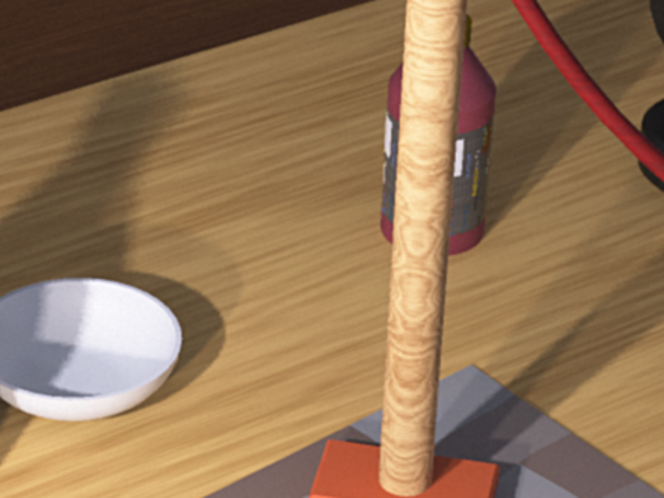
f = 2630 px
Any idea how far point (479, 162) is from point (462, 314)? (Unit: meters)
0.1 metres.
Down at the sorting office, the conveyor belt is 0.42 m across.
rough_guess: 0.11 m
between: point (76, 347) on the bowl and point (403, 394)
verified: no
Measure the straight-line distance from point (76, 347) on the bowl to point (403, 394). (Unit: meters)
0.24 metres.
